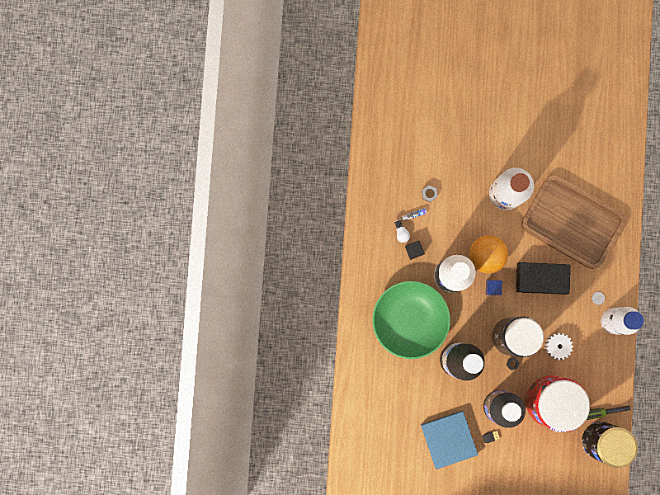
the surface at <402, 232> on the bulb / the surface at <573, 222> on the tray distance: 0.3 m
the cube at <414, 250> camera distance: 1.96 m
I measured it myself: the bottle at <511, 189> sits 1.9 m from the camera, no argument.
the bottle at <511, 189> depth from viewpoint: 1.9 m
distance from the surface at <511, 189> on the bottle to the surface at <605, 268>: 0.26 m
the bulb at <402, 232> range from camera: 2.01 m
